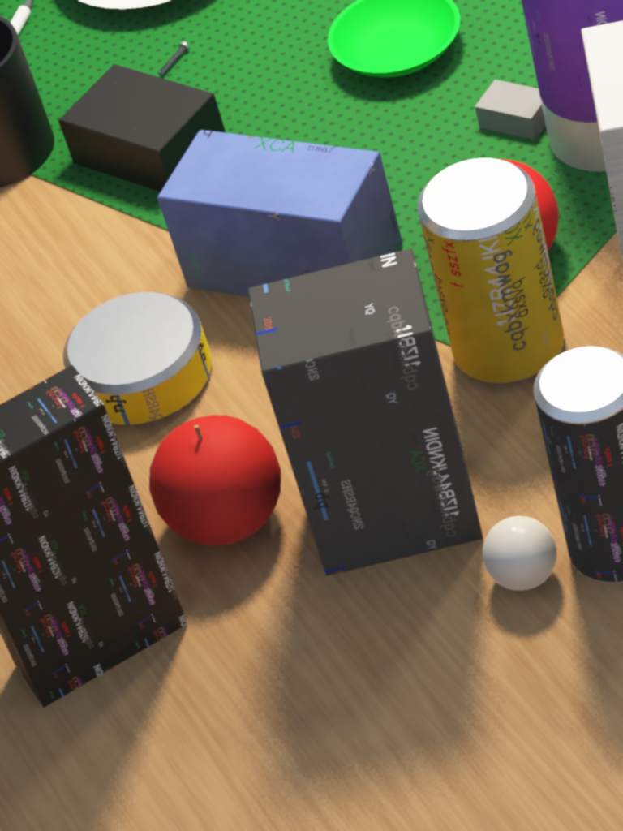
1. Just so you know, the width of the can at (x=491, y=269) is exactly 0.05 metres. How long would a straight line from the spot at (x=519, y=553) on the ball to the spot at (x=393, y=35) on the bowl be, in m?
about 0.39 metres
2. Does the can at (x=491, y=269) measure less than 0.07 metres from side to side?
yes
